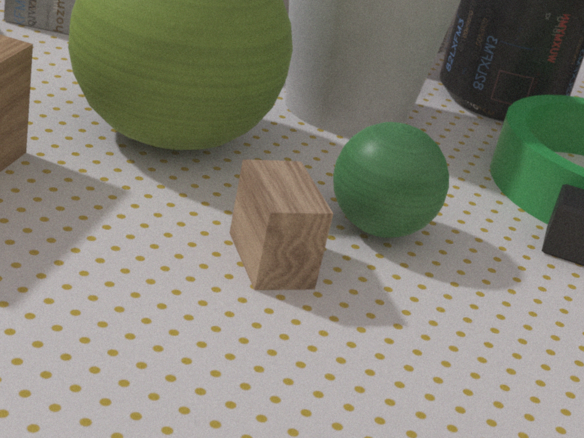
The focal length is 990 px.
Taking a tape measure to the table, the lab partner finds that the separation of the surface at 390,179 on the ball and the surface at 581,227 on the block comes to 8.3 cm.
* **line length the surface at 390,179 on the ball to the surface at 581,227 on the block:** 8.3 cm
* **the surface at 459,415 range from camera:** 29.4 cm
